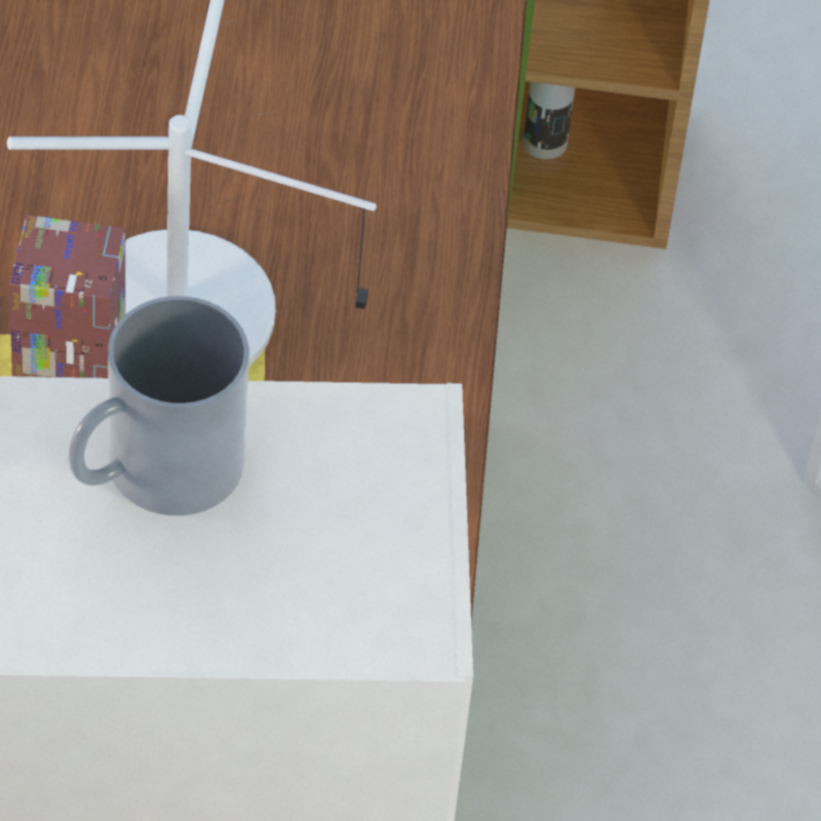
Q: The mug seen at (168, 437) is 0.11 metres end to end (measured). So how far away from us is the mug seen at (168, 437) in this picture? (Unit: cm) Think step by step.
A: Real size ≈ 11.0 cm (from the question)
Opposite edges: (137, 505), (215, 304)
Size in the image = sqrt((215 - 137)^2 + (505 - 304)^2) = 216 px
Focal length ≈ 4010 px
Distance from the camera = focal length * real size / size in the image = 4010 * 11.0 / 216 = 204.2 cm
